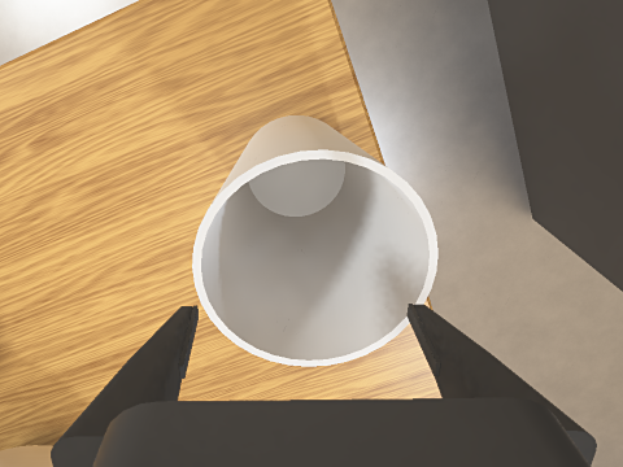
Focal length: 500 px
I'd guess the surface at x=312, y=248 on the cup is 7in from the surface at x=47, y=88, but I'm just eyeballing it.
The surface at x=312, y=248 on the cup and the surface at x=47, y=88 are 6in apart.
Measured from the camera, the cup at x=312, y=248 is 10in away.
